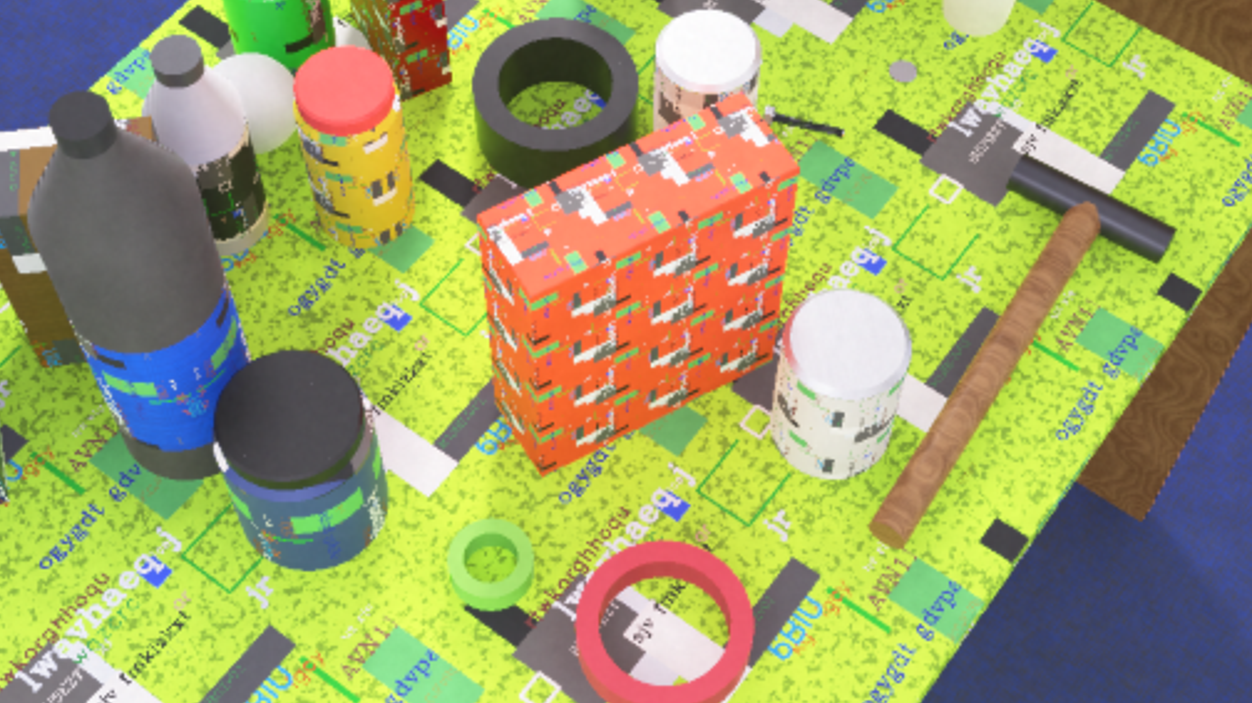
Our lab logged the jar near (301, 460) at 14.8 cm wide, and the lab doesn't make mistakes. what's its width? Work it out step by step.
Physical span ≈ 14.8 cm (given)
There's nothing to calculate: the width is 14.8 cm.
